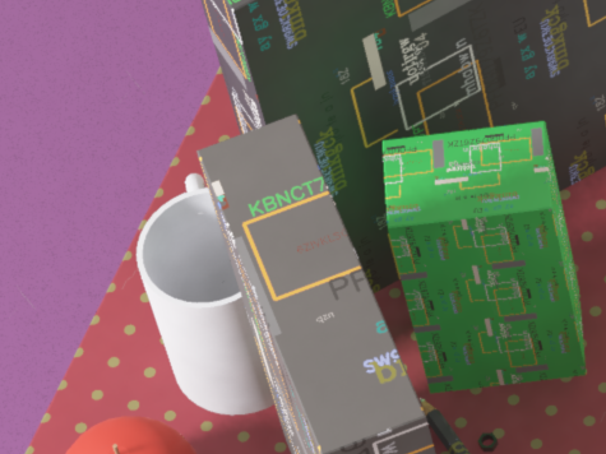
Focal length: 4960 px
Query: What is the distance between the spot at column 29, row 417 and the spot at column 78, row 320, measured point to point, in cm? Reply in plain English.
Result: It's about 9 cm.
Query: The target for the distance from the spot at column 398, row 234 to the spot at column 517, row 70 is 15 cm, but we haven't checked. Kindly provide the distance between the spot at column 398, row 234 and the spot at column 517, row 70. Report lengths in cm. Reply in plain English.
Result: It comes to 14 cm.
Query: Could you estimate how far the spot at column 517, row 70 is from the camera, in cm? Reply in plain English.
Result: It's roughly 275 cm from the lens.
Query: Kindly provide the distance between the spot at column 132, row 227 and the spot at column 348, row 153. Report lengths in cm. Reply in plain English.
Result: Close to 126 cm.
